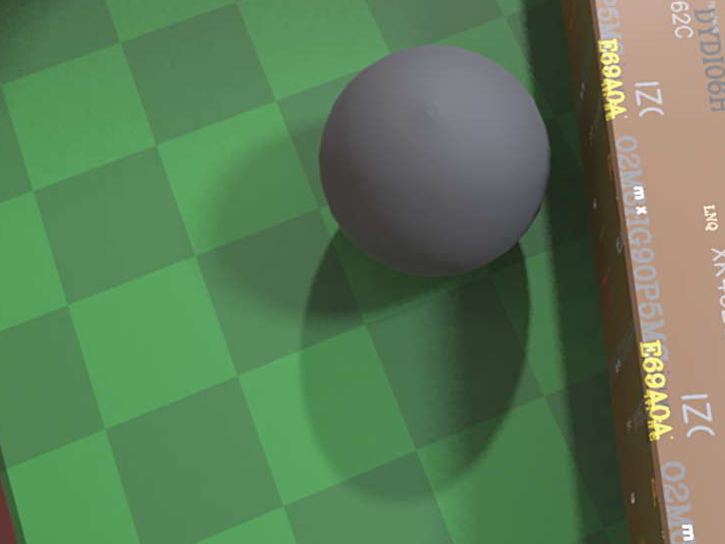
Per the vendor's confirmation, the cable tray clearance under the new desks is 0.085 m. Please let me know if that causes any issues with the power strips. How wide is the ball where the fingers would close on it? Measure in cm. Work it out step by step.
Depth ≈ 21.3 cm
Opposite edges: (325, 197), (543, 124)
Apparent size = √((543 − 325)² + (197 − 124)²) = 230 px
Focal length ≈ 1200 px
Real size = depth × apparent size / focal length = 21.3 × 230 / 1200 = 4.1 cm
